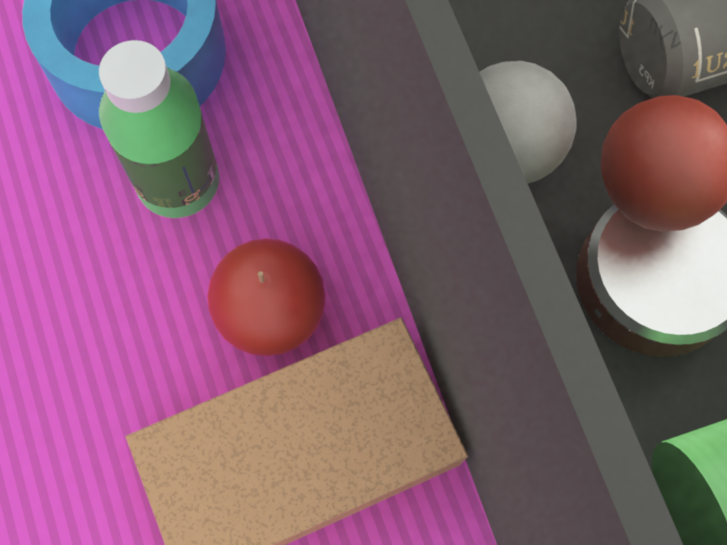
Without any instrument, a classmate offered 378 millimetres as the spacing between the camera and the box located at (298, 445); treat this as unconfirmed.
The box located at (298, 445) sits 451 millimetres from the camera.
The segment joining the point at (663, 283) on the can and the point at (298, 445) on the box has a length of 202 millimetres.
